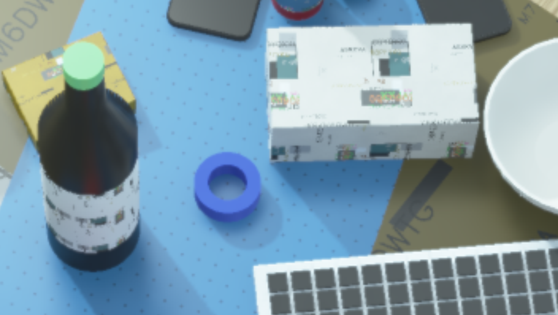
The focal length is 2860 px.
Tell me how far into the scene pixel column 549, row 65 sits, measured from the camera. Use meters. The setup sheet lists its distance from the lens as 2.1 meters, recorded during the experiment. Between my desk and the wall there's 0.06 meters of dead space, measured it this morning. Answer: No need to estimate: it's 2.1 meters.
